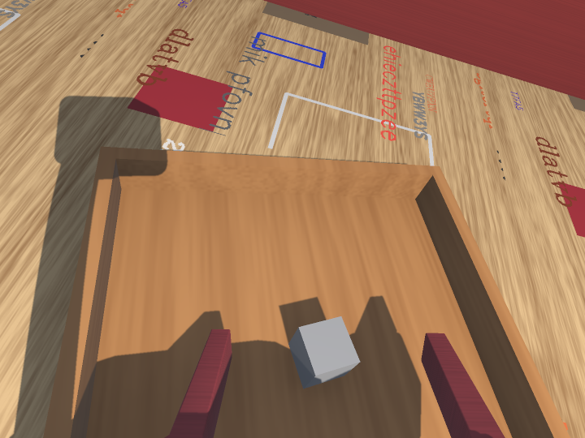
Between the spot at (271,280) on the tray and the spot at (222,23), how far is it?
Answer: Approx. 21 cm.
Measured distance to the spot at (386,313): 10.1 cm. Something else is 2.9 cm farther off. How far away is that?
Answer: 13 cm.
